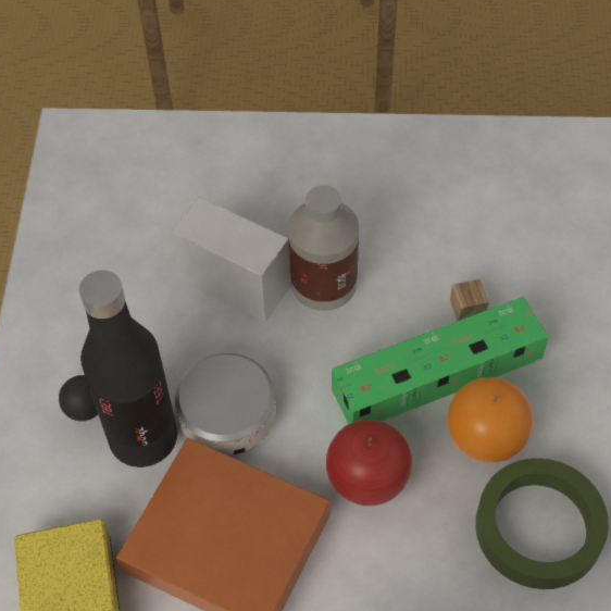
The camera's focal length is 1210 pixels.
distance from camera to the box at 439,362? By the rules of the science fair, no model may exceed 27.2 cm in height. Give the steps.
Actual span: about 19.1 cm
Endpoints: (337, 402), (542, 325)
Apparent span = sqrt((542 - 337)^2 + (402 - 325)^2) = 219 px
Depth = focal length * actual span / apparent span = 1210 * 19.1 / 219 = 105.5 cm
